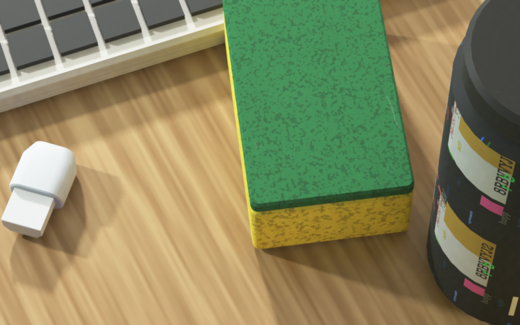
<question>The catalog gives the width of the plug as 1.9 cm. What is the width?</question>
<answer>1.9 cm</answer>
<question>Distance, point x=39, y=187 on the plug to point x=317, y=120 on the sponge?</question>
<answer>around 9.6 cm</answer>
